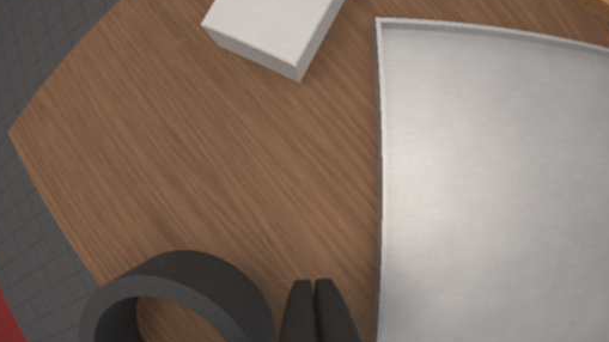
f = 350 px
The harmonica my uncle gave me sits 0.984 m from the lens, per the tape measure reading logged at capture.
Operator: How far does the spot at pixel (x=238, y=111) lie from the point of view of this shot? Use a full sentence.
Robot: The distance between the lens and the spot at pixel (x=238, y=111) is 0.179 m.
